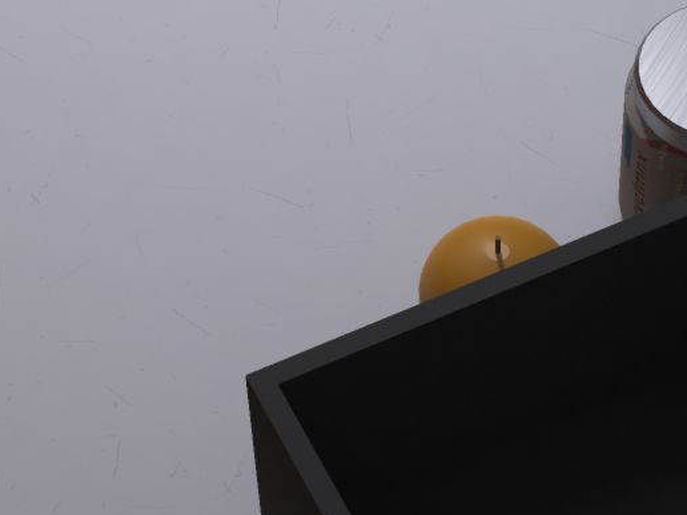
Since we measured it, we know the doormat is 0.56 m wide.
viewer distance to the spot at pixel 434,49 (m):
1.5
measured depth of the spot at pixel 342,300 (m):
1.41
